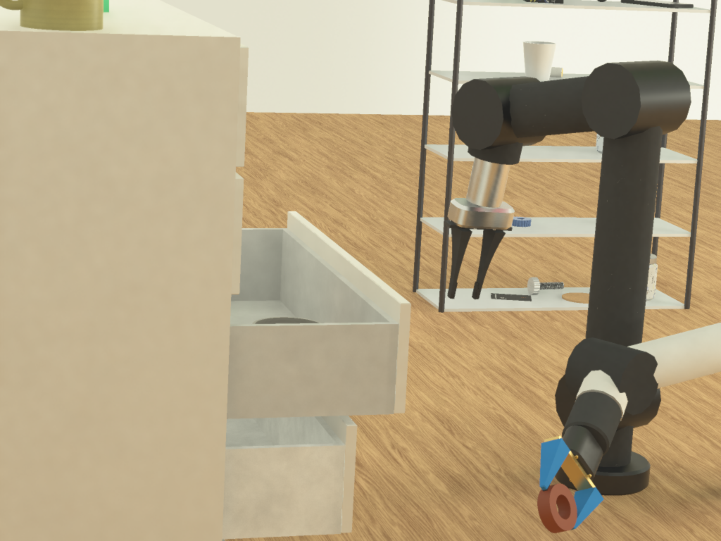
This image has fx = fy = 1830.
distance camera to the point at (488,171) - 2.8 m
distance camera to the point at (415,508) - 2.56 m
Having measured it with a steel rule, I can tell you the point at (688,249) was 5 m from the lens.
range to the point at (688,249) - 5 m
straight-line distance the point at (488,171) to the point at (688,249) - 2.05 m
